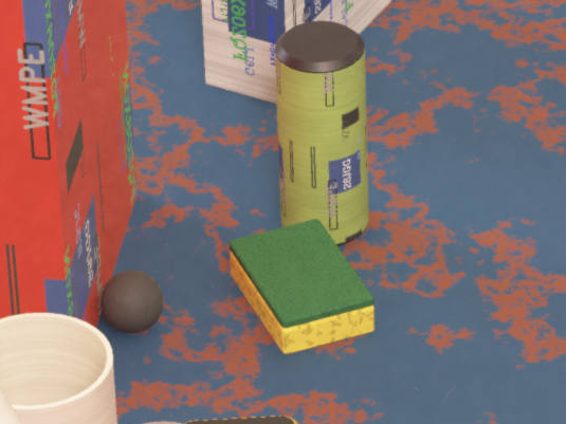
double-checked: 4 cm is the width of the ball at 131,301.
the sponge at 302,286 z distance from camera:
288 cm.
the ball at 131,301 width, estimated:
4 cm.
